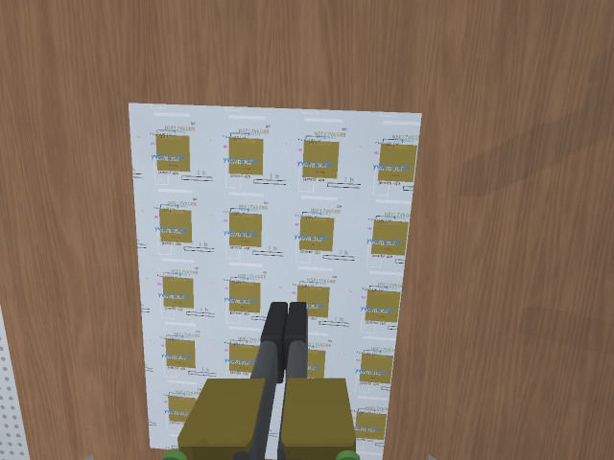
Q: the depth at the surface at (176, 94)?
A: Approximately 18.8 cm.
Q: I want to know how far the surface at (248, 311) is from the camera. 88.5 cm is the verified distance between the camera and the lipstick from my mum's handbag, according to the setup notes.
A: Its depth is about 21.3 cm.
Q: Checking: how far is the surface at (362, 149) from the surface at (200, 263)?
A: Around 15.1 cm, point to point.
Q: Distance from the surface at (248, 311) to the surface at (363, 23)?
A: Straight line: 22.4 cm.
